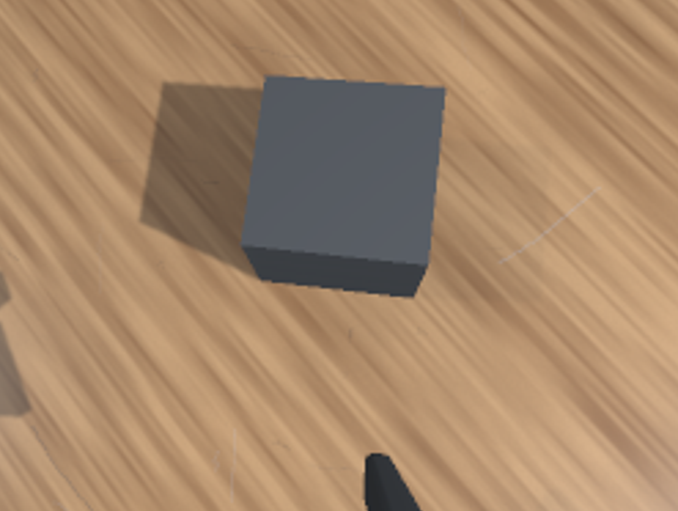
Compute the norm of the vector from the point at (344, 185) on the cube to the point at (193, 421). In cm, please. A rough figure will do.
about 8 cm
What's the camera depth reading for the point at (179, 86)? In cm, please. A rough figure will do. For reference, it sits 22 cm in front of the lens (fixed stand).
22 cm
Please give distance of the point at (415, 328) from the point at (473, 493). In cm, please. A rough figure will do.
about 4 cm
